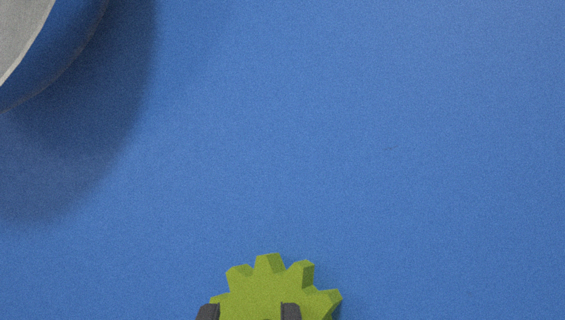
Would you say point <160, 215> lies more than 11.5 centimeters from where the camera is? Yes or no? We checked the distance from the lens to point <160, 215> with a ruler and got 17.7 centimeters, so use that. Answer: yes
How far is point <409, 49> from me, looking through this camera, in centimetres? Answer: about 13.5 centimeters
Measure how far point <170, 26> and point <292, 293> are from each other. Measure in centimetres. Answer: about 13.8 centimeters
